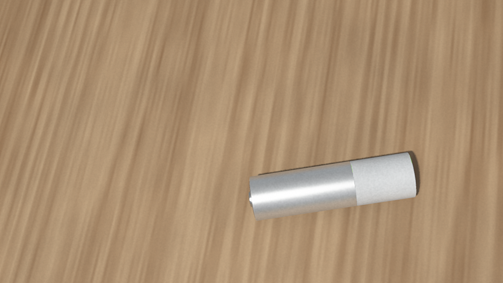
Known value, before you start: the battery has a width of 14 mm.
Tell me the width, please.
14 mm wide.

